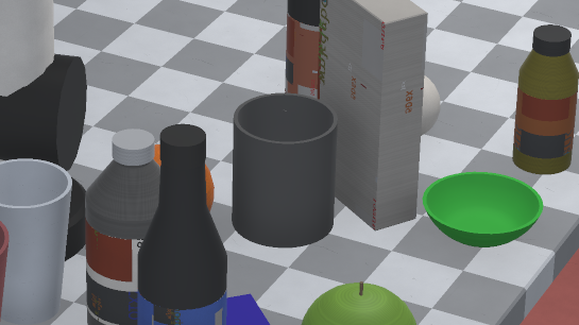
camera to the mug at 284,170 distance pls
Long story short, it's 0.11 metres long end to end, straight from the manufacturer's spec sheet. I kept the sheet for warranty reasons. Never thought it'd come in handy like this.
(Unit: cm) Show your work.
Actual span = 11.0 cm (from the question)
Opposite edges: (280, 246), (286, 94)
Span in the image = sqrt((286 - 280)^2 + (246 - 94)^2) = 152 px
Focal length: about 2720 px
Depth = focal length * actual span / span in the image = 2720 * 11.0 / 152 = 196.8 cm
